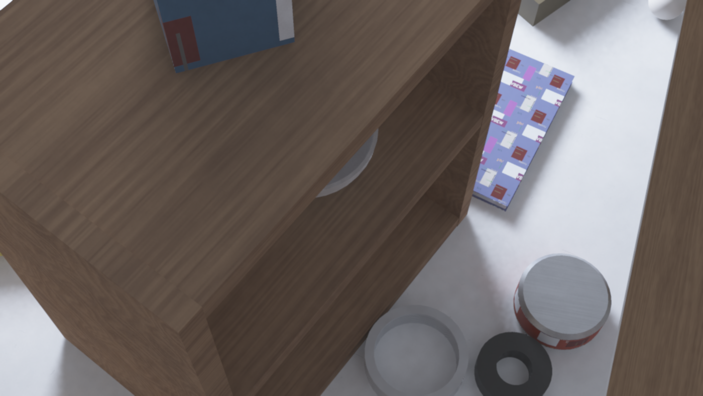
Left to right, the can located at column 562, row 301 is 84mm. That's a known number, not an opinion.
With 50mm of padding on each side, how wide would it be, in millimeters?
184mm.
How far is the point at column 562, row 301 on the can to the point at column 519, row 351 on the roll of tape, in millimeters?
60mm.
